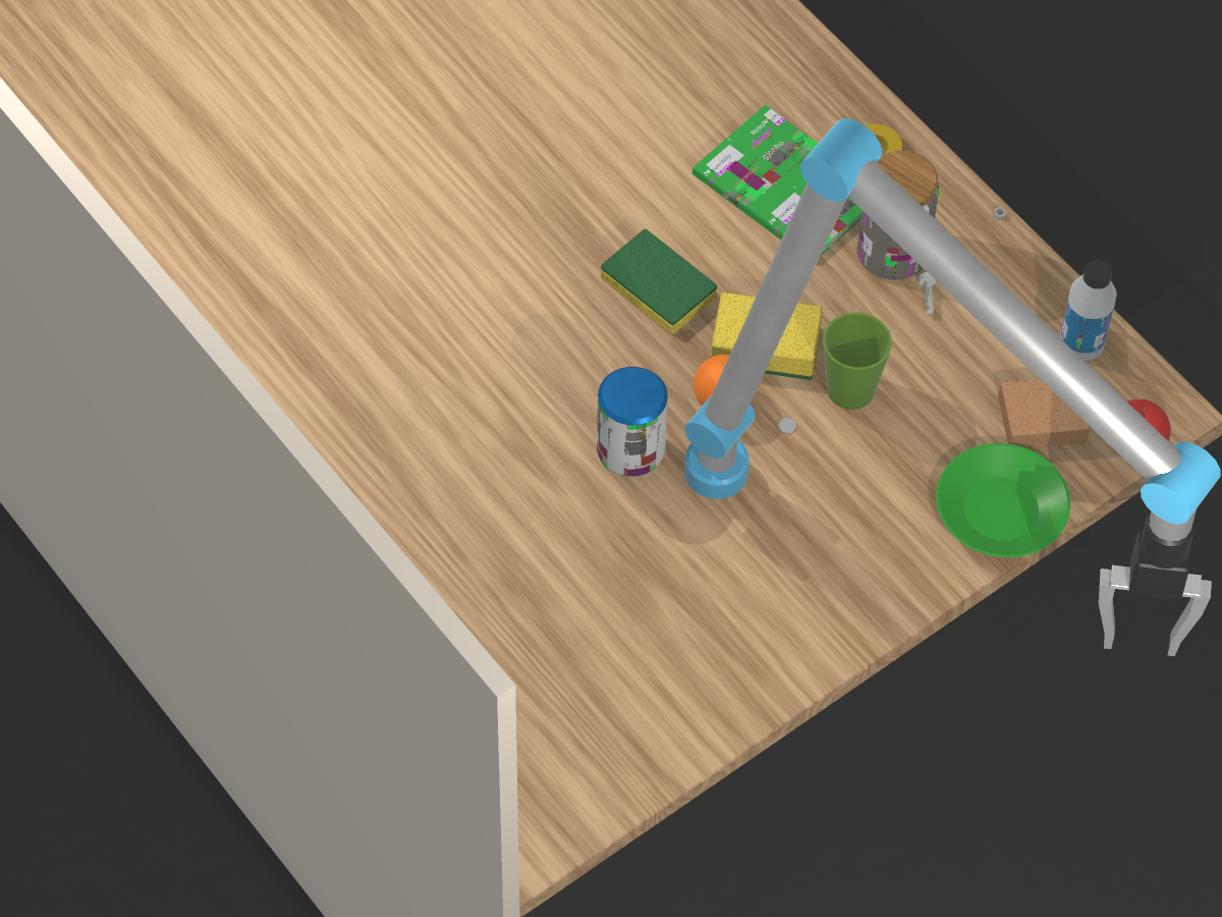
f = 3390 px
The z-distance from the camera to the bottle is 3.67 metres.
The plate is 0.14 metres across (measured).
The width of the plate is 0.14 metres.
